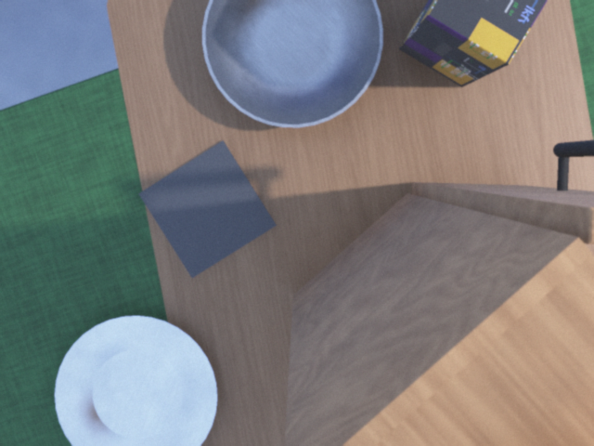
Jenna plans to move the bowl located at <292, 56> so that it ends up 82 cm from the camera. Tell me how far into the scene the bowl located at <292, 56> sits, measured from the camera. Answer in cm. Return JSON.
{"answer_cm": 97.5}
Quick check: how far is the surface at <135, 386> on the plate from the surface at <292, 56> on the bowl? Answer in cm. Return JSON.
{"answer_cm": 36.5}
